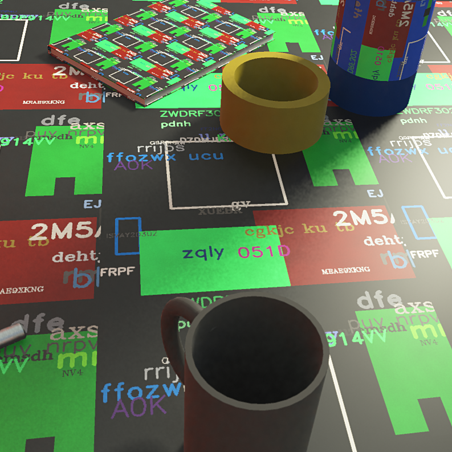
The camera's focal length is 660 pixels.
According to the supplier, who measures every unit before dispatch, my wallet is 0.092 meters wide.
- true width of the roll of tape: 0.094 meters
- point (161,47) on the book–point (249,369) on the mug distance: 0.428 meters
